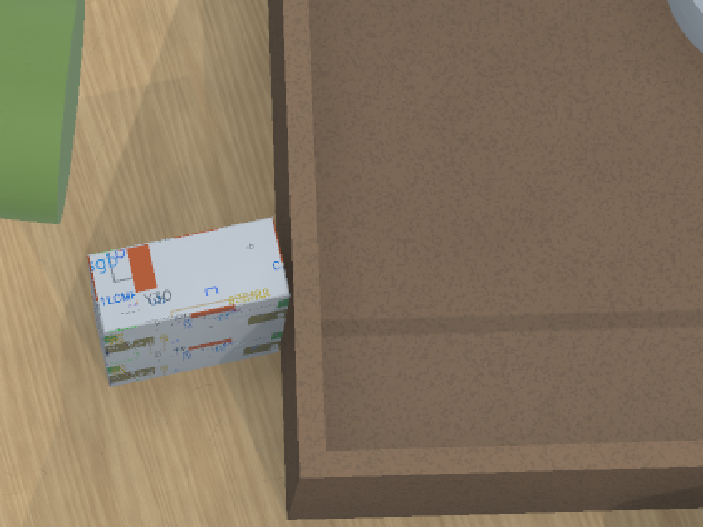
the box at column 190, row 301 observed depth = 1.5m
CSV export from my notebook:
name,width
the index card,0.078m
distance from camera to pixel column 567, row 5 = 1.71m
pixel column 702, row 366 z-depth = 1.67m
